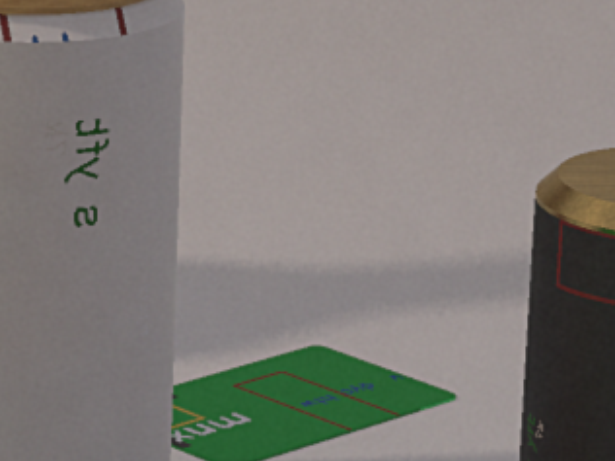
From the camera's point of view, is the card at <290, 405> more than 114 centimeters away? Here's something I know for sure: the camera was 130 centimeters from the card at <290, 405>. yes
